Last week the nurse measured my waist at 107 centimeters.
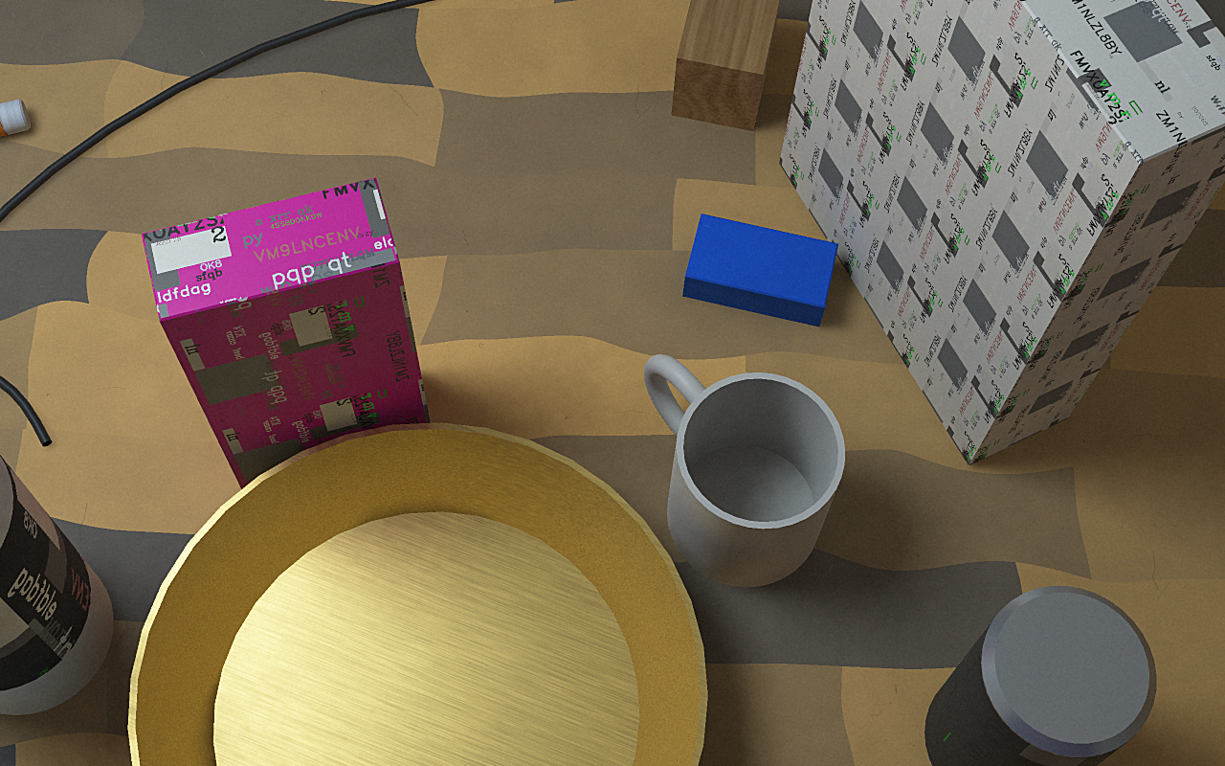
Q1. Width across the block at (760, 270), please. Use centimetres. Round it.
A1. 4

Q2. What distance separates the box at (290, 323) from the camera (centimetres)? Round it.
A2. 65

